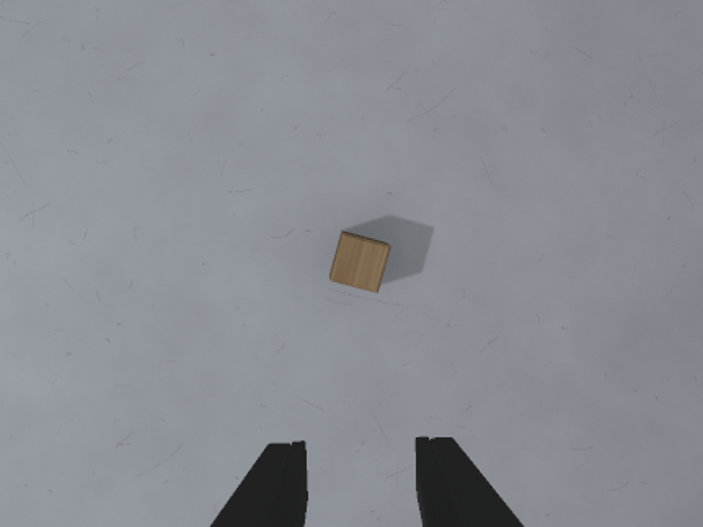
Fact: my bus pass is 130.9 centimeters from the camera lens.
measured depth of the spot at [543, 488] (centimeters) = 42.6
